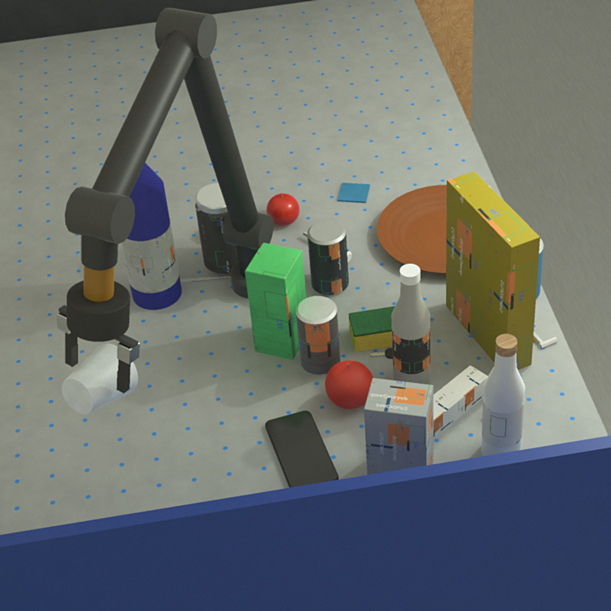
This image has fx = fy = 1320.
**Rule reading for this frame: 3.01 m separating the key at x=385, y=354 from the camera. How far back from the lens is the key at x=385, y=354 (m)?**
3.01 m

